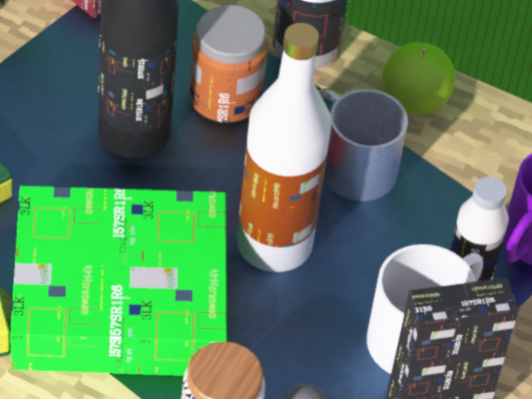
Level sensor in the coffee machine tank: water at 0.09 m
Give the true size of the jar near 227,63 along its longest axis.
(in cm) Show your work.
Distance from the camera ≈ 224.7 cm
Endpoints: (224, 121), (232, 5)
Size in the image = √((232 − 224)² + (121 − 5)²) = 116 px
Focal length ≈ 2190 px
True size = distance from the camera × size in the image / focal length = 224.7 × 116 / 2190 = 11.9 cm
